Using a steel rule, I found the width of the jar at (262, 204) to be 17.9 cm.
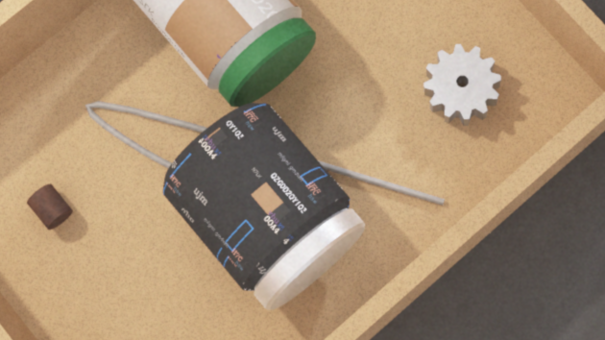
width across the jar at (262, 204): 17.9 cm
